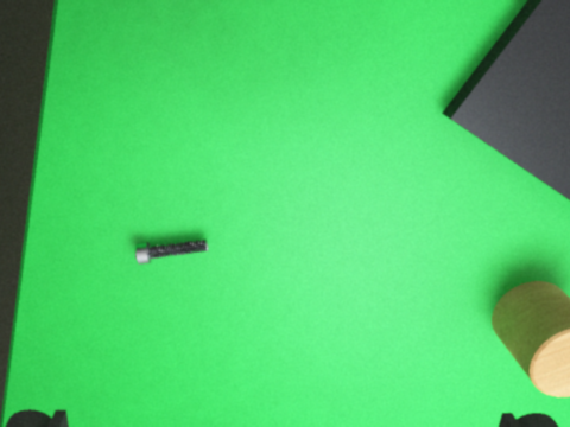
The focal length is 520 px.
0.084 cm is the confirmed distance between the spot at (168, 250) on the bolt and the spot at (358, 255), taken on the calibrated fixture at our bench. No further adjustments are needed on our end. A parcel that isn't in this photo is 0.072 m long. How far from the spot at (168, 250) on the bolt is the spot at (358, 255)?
I think there's been a mix-up: it looks like 0.084 m, not 0.084 cm.
